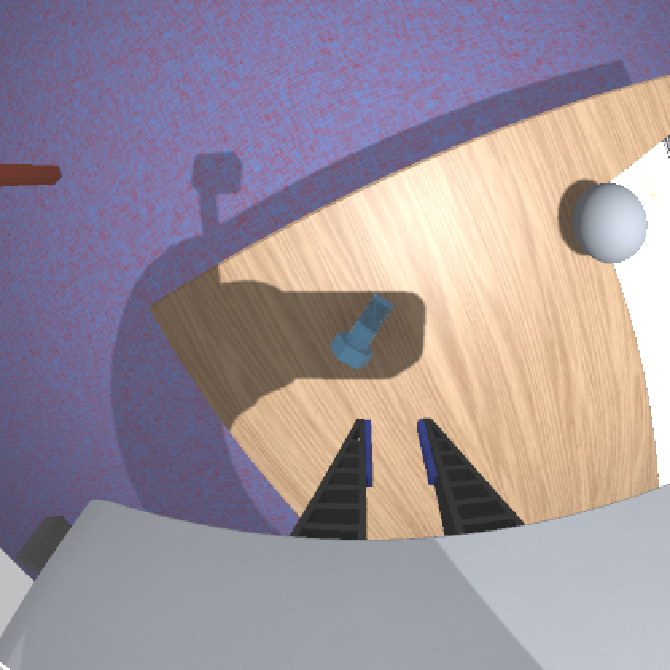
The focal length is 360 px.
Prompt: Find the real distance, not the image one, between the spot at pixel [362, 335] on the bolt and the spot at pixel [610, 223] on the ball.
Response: 0.177 m

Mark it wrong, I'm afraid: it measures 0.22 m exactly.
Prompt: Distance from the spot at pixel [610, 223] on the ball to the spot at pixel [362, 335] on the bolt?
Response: 0.22 m

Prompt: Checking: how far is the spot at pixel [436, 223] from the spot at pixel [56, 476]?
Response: 2.409 m

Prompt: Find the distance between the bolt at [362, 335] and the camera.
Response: 0.286 m

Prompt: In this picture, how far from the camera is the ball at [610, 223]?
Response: 0.205 m

